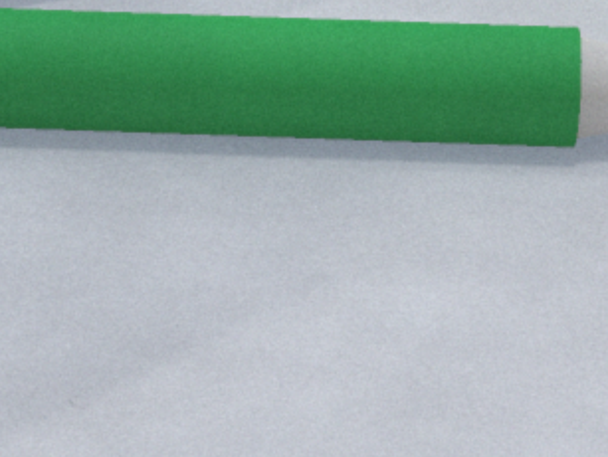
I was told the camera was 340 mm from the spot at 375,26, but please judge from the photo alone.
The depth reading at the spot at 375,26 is 444 mm.
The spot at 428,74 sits 440 mm from the camera.
